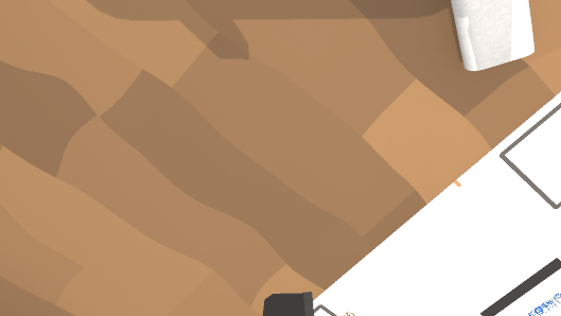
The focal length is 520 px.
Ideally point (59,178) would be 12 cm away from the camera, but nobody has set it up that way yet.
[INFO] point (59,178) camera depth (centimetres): 16
